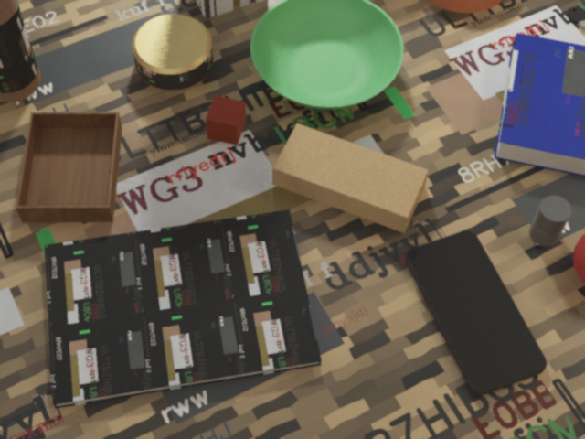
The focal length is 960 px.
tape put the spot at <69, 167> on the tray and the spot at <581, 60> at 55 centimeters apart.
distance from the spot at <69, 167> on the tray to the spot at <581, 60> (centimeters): 55
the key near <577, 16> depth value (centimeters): 109.2
